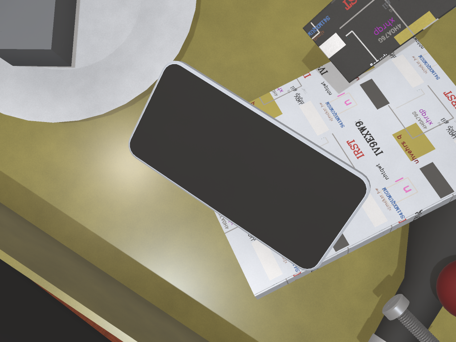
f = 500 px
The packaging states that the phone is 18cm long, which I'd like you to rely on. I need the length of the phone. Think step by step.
Real span = 18.0 cm, as given
So the length is 18.0 cm.
